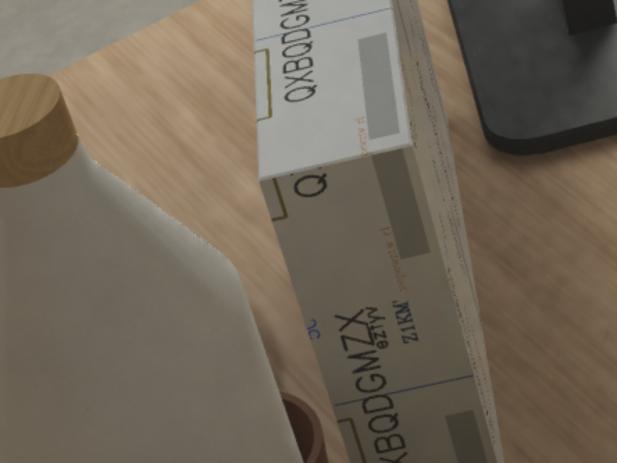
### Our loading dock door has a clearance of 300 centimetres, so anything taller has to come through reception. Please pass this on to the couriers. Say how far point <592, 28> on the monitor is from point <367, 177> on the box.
Approximately 38.6 centimetres

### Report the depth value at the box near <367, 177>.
Approximately 73.1 centimetres

